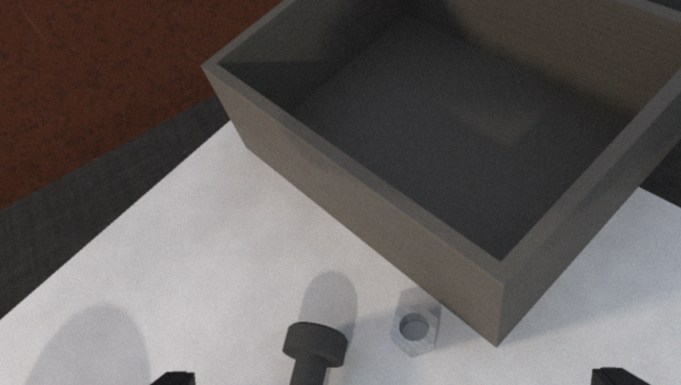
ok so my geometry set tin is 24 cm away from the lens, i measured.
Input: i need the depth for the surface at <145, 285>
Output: About 24 cm from the camera.
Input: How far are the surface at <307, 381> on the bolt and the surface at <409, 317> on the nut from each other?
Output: approx 4.5 cm
